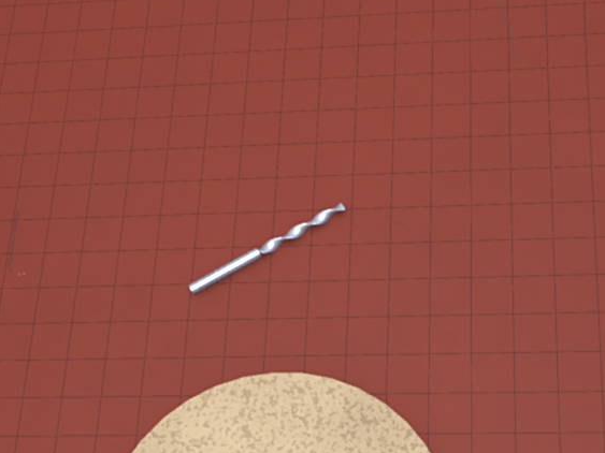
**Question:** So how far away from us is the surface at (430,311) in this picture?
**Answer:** Seen from the camera, the surface at (430,311) lies at a depth of 0.437 meters.

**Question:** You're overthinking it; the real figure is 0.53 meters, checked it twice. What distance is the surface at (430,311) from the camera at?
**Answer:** The distance from the camera to the surface at (430,311) is 0.53 meters.

